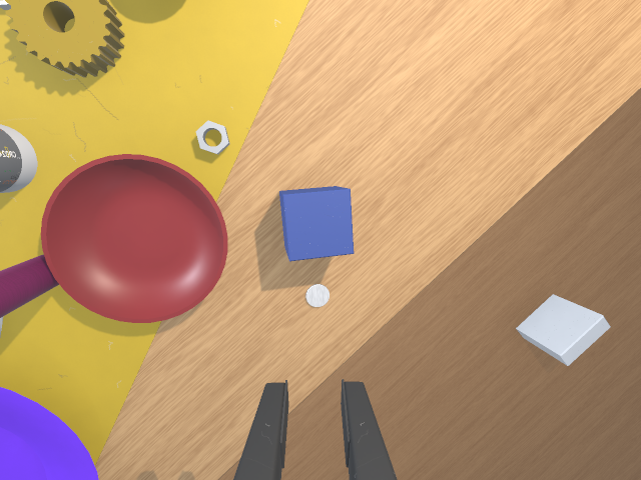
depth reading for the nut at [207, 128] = 22.7 centimeters
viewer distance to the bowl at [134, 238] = 23.9 centimeters
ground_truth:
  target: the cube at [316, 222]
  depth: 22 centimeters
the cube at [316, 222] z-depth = 22 centimeters
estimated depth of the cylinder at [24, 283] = 19.5 centimeters
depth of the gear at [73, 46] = 19.5 centimeters
